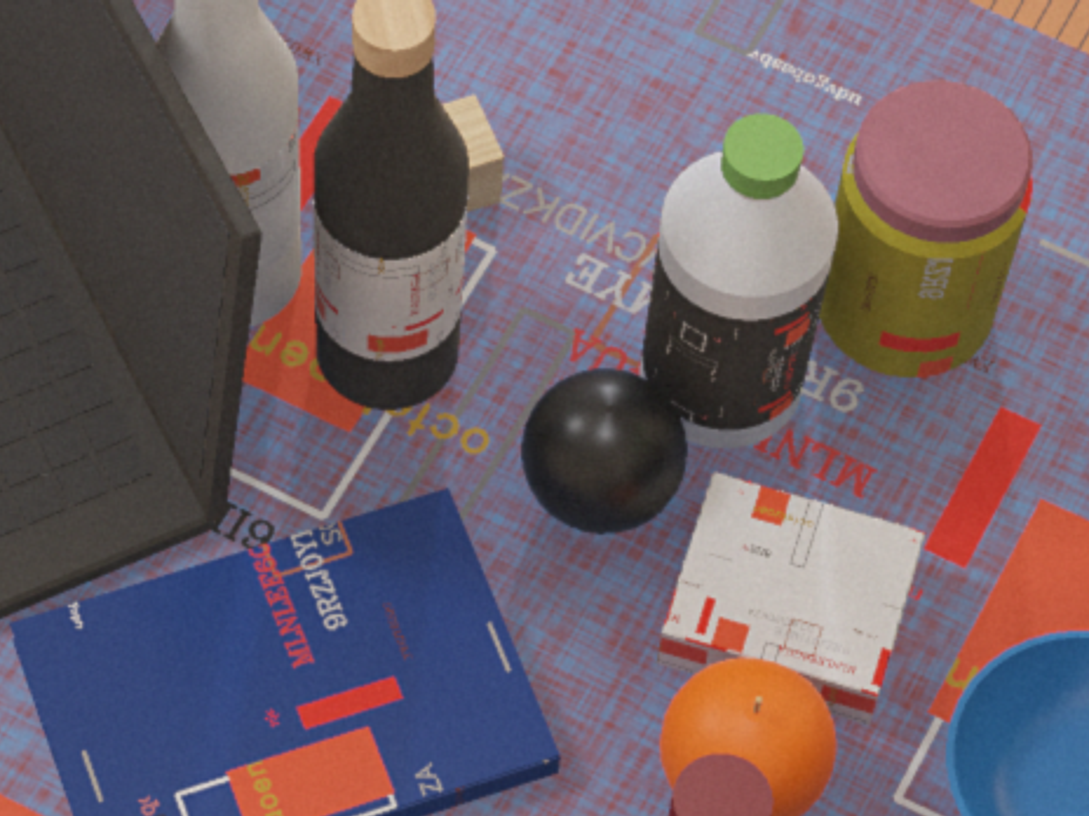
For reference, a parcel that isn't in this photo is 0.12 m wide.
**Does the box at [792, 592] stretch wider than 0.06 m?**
Yes.

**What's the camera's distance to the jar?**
Close to 1.38 m.

